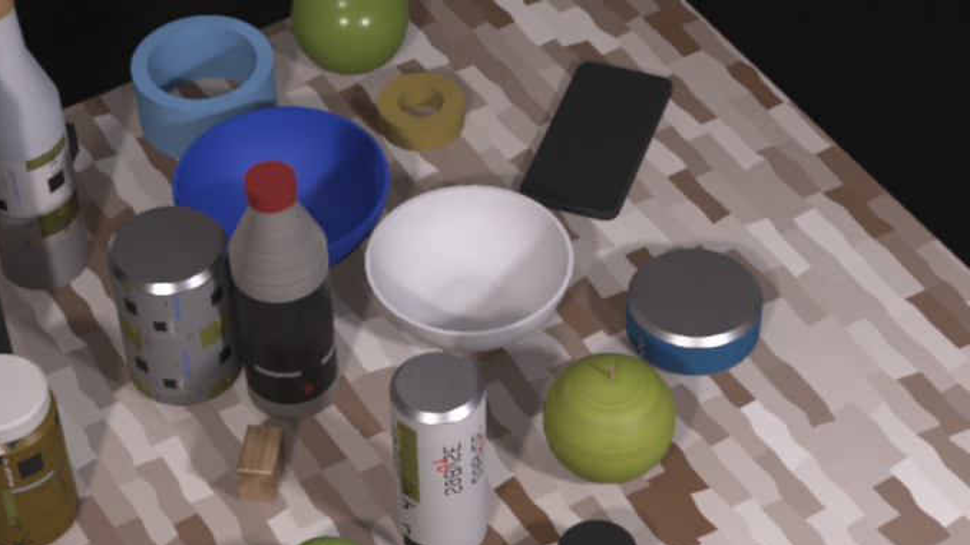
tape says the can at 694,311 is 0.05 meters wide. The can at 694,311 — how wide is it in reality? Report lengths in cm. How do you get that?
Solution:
Actual size ~ 5.0 cm (given)
Answer: 5.0 cm
